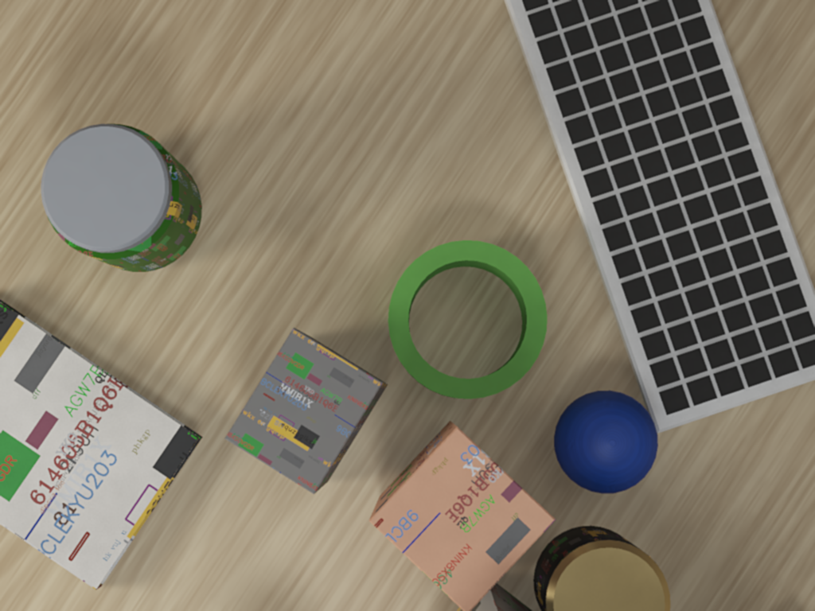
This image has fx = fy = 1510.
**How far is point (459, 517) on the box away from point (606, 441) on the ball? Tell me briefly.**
My estimate is 0.17m.

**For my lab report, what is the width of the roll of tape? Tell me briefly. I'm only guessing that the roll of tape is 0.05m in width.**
I'd say 0.1m.

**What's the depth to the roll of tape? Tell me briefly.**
Looks like 0.97m.

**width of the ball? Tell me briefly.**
Somewhere near 0.07m.

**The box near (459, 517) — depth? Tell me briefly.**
The camera is 0.8m from the box near (459, 517).

